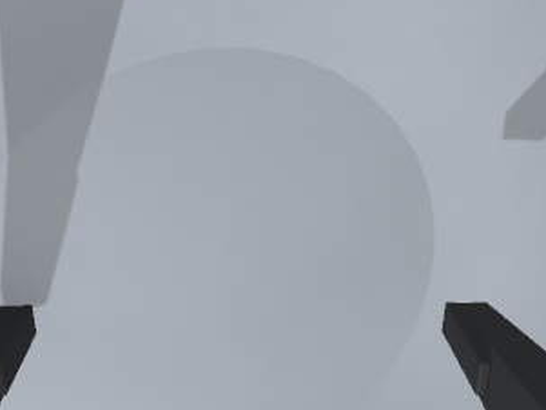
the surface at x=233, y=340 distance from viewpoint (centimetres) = 18.1
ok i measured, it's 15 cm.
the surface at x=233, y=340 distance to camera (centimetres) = 15
